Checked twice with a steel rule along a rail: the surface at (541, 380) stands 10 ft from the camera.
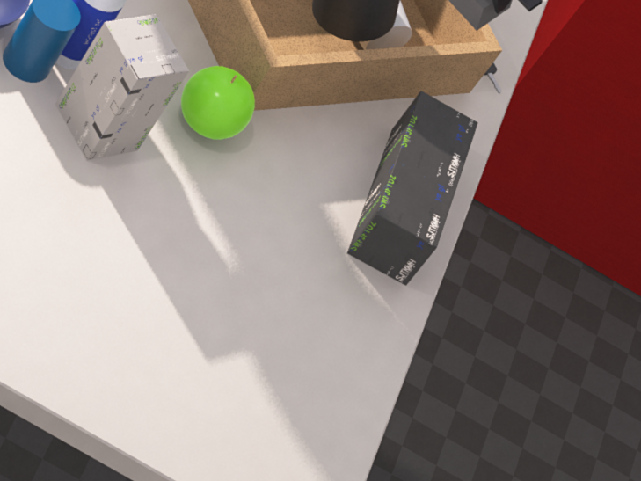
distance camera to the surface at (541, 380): 10 ft
